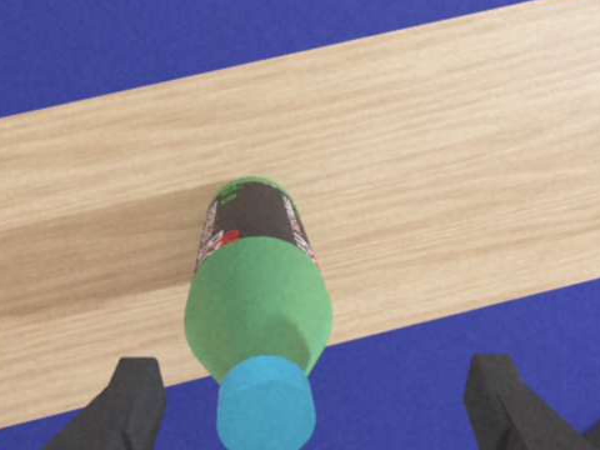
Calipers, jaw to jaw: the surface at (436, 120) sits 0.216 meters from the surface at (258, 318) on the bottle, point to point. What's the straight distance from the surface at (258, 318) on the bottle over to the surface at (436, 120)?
0.216 meters
